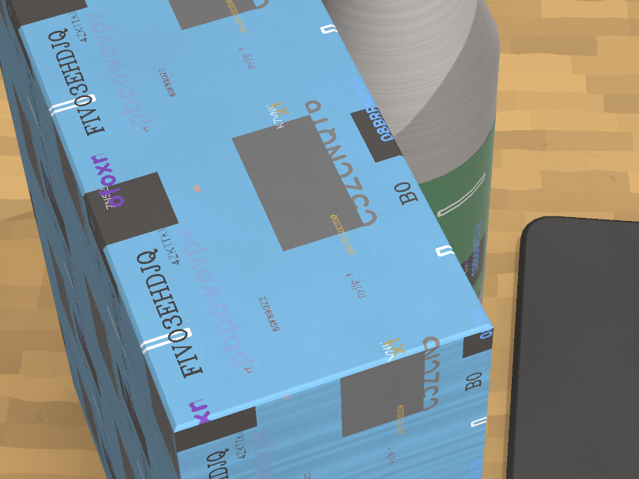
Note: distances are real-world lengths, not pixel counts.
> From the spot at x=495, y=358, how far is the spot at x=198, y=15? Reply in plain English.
A straight line from the spot at x=495, y=358 to the spot at x=198, y=15 would be 9 inches long.
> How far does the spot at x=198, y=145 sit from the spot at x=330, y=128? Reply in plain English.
The straight-line distance between the spot at x=330, y=128 and the spot at x=198, y=145 is 1 inch.
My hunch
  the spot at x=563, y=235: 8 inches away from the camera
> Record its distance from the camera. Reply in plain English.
The depth at the spot at x=563, y=235 is 25 inches.
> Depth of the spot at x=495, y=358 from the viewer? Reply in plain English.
Relative to the camera, the spot at x=495, y=358 sits at a depth of 24 inches.
